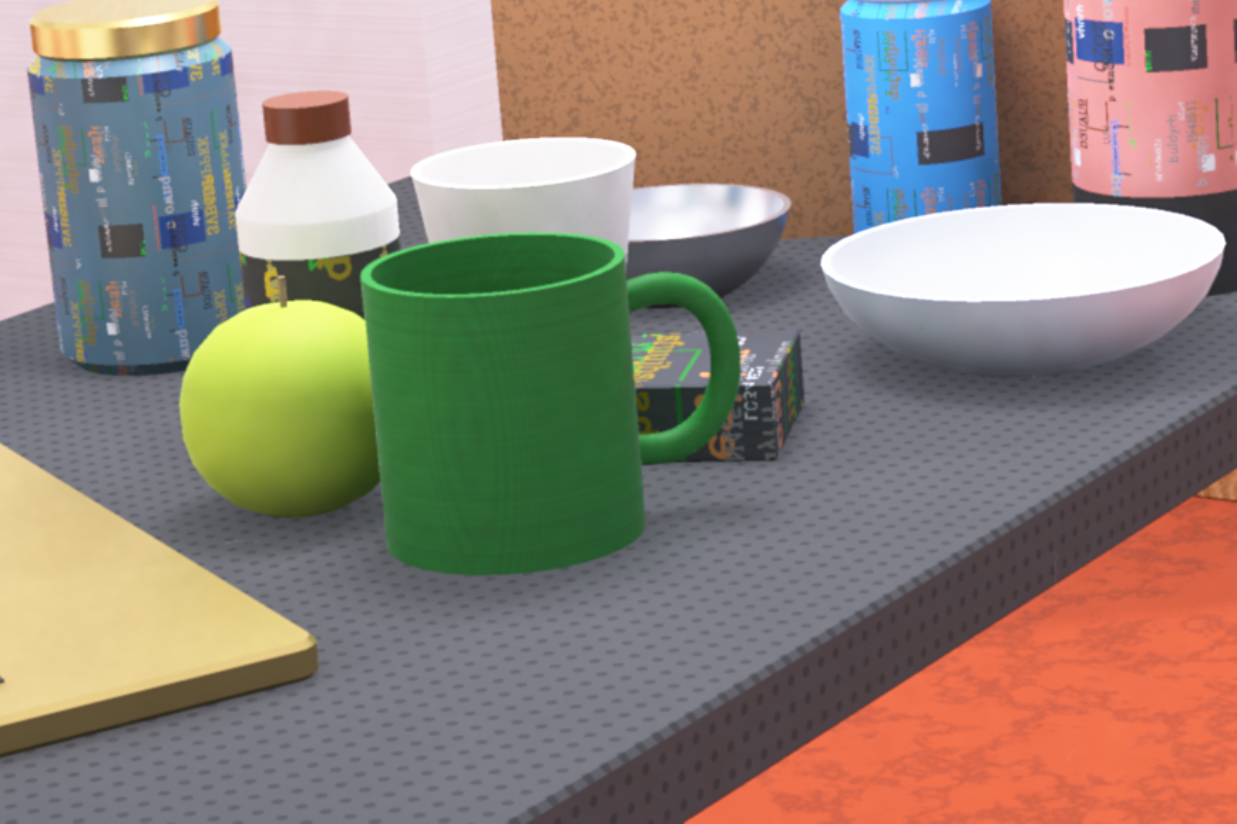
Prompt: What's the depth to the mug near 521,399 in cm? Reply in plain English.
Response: Close to 111.4 centimetres.

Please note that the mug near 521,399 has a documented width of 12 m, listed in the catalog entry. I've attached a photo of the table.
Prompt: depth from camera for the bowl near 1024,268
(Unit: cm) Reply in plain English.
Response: 137.9 centimetres, roughly.

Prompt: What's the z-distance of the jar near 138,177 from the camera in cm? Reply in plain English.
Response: The depth is 137.6 centimetres.

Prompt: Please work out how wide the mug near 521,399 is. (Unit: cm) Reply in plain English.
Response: Roughly 11.9 centimetres. The 12 m figure must have the wrong number or unit.

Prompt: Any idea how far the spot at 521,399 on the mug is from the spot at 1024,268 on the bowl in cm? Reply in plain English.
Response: Somewhere around 32.8 centimetres.

